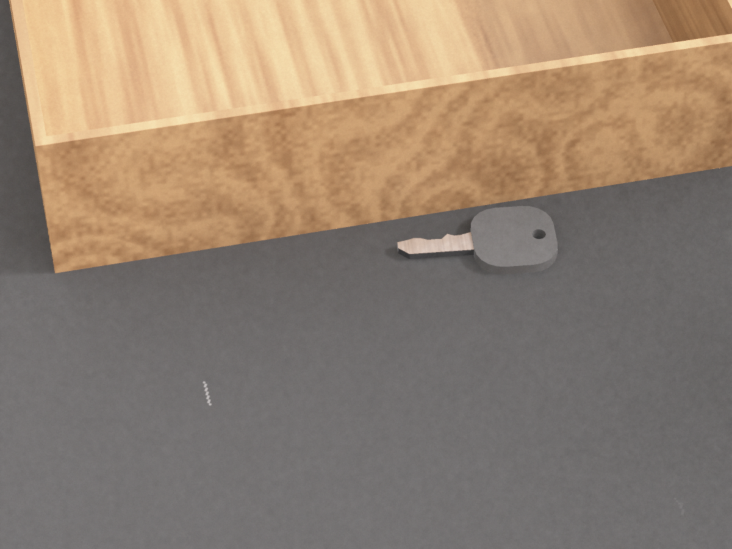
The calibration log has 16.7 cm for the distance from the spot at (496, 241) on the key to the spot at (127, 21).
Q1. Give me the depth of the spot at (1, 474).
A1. 64.3 cm.

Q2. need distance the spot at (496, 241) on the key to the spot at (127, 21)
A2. 16.7 cm.

